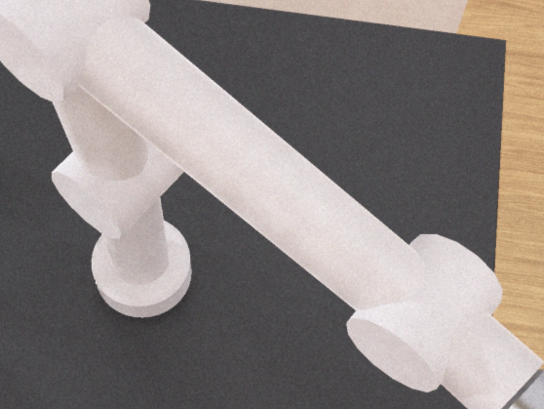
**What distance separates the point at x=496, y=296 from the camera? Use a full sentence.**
The point at x=496, y=296 has a depth from the camera of 53.8 cm.

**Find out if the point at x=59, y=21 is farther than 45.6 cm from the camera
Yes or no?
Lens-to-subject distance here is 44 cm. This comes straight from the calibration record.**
no

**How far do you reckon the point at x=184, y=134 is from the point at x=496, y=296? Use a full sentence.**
Between the point at x=184, y=134 and the point at x=496, y=296, the distance is 19.6 cm.

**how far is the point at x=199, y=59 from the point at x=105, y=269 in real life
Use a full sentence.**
Between the point at x=105, y=269 and the point at x=199, y=59, the distance is 24.3 cm.

